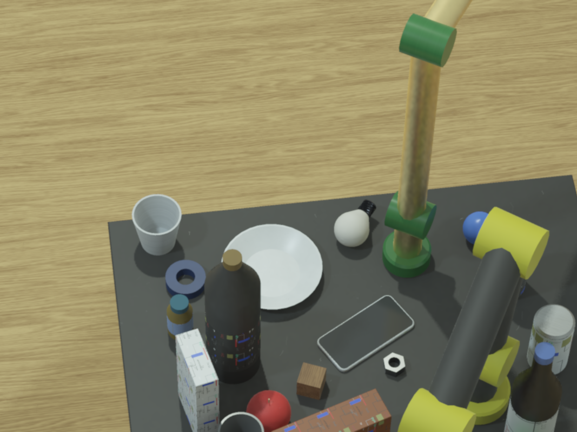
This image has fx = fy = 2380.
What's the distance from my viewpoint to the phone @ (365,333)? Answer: 12.8 feet
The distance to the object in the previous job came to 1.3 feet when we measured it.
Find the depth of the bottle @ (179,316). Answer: 12.6 feet
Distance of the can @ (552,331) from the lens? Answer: 12.4 feet
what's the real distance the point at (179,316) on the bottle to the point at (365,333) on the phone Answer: 1 foot
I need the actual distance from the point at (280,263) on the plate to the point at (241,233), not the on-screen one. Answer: 0.3 feet
